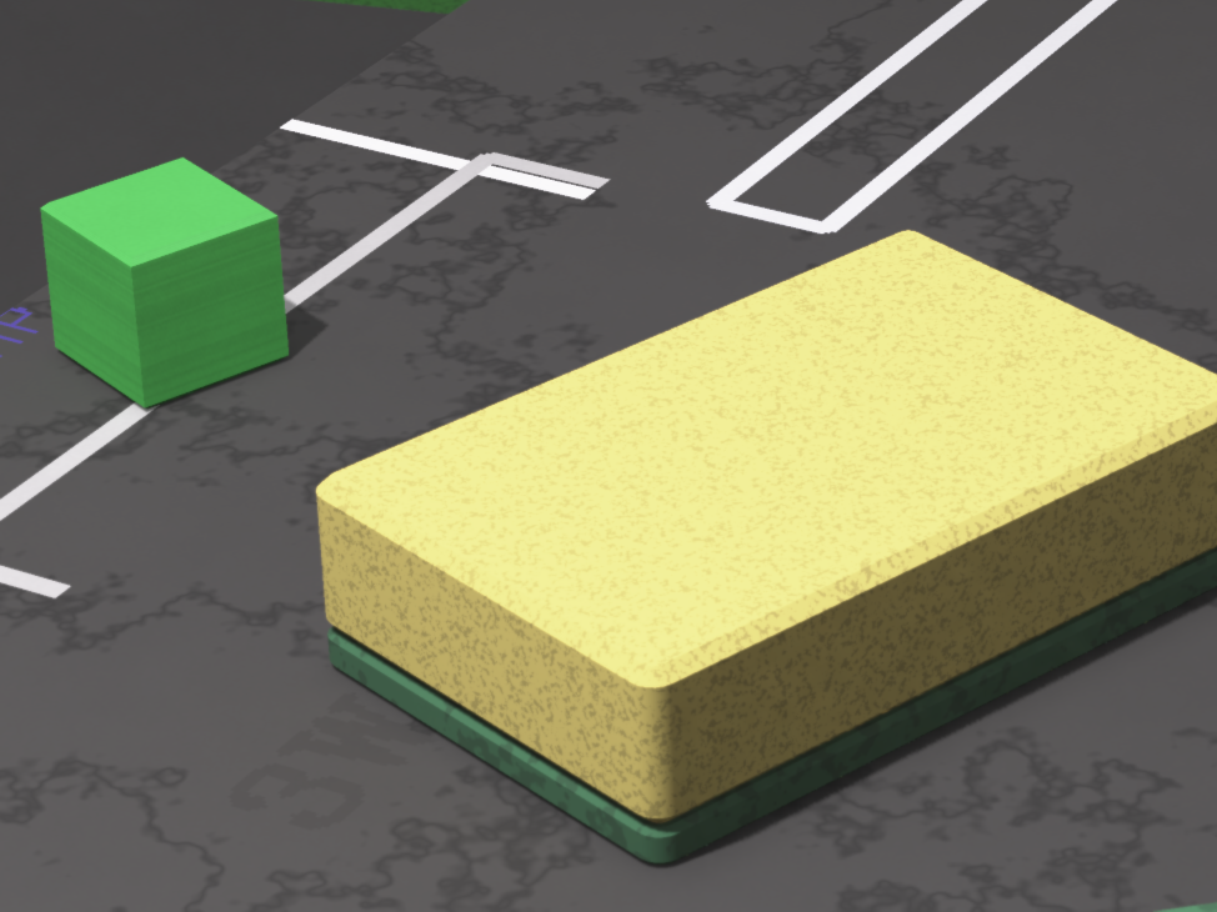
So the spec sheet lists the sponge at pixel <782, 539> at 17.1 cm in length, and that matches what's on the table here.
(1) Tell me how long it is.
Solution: It's 17.1 cm long.
